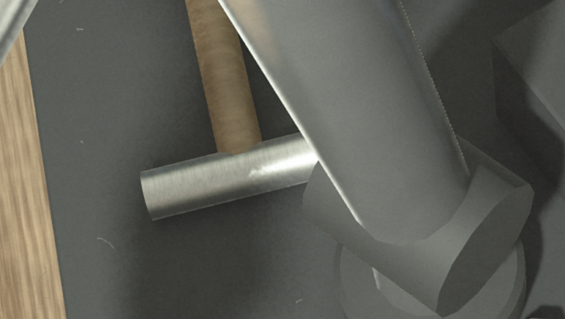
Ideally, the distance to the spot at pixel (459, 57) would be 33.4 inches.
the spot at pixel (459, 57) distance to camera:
42 inches
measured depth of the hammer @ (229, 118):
41 inches
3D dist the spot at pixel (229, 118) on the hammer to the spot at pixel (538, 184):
6.7 inches
